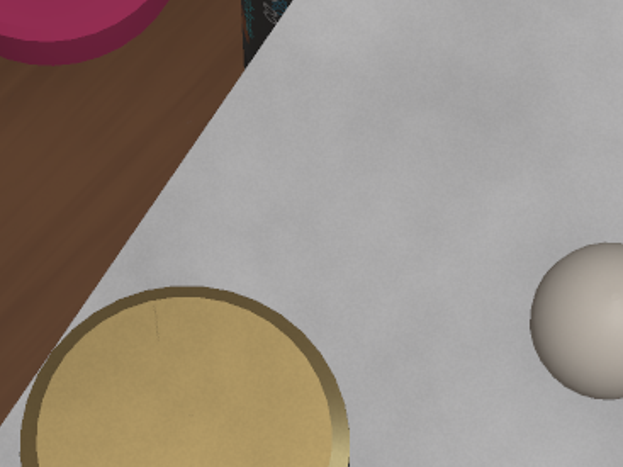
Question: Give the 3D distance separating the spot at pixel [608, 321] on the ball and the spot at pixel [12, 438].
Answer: 0.16 meters

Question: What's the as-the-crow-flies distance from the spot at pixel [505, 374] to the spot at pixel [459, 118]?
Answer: Estimated: 0.07 meters.

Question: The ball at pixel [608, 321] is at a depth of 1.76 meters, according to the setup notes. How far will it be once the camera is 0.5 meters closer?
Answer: It works out to 1.26 meters.

